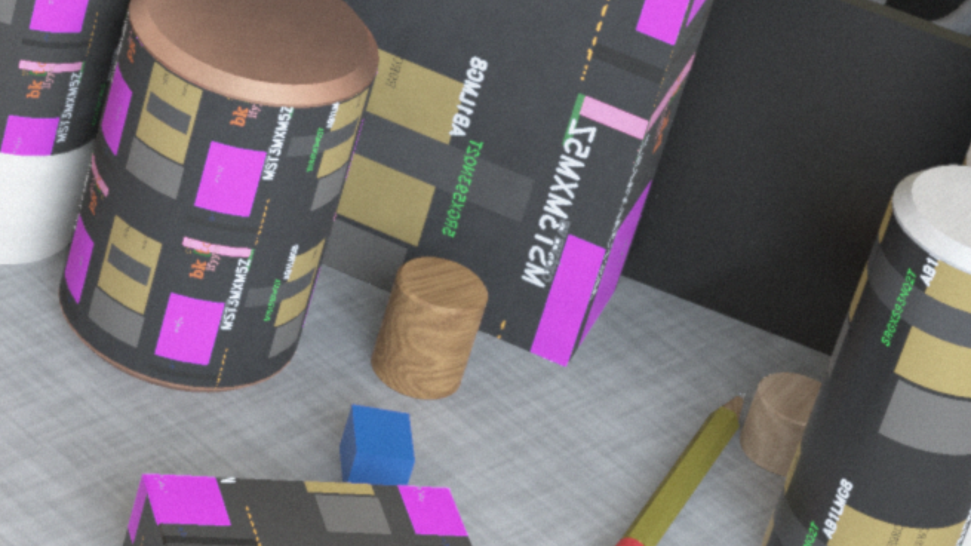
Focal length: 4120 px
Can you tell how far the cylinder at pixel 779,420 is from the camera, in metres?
1.236
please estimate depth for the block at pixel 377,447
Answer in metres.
1.187
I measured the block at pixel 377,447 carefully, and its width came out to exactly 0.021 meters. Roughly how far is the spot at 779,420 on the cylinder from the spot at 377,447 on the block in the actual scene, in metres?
0.134
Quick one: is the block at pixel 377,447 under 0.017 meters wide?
no
